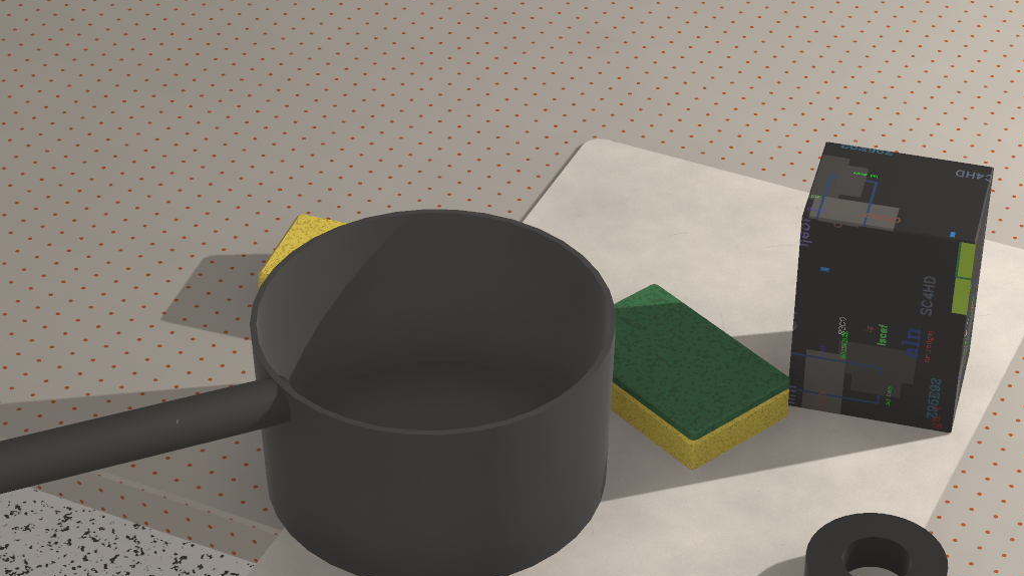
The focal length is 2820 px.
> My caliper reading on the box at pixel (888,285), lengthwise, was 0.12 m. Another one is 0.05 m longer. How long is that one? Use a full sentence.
It works out to 0.17 m.
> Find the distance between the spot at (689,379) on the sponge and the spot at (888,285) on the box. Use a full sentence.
The vector from the spot at (689,379) on the sponge to the spot at (888,285) on the box has a length of 0.1 m.
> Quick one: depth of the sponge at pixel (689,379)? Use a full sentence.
The camera sees the sponge at pixel (689,379) at a depth of 1.25 m.
